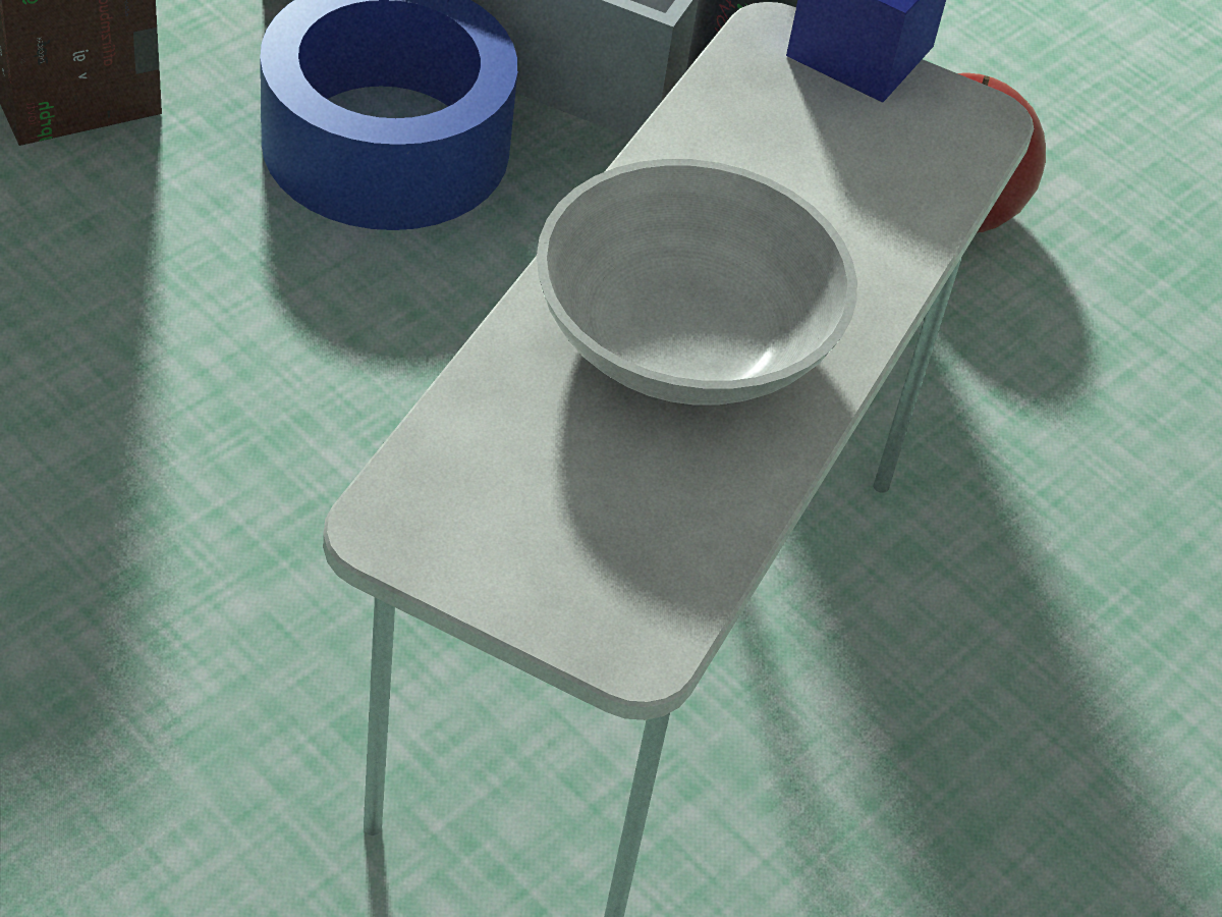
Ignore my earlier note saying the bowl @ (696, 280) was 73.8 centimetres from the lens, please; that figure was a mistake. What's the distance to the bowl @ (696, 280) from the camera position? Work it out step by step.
Real size ≈ 9.3 cm
Opposite edges: (540, 282), (856, 282)
Apparent size = 856 - 540 = 316 px
Focal length ≈ 2270 px
Depth = focal length * real size / apparent size = 2270 * 9.3 / 316 = 66.8 cm
